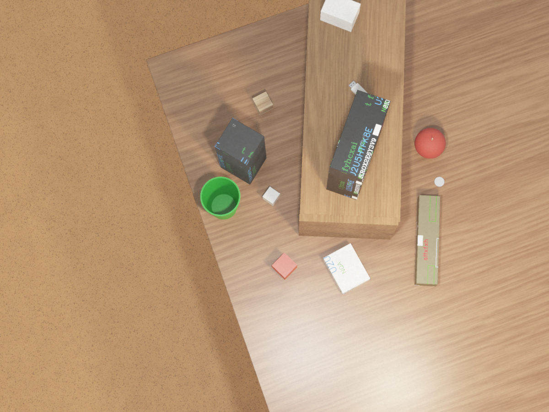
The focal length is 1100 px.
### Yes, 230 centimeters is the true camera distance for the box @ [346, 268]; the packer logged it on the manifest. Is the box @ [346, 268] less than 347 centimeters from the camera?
Yes.

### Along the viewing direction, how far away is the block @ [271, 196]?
Around 233 centimeters.

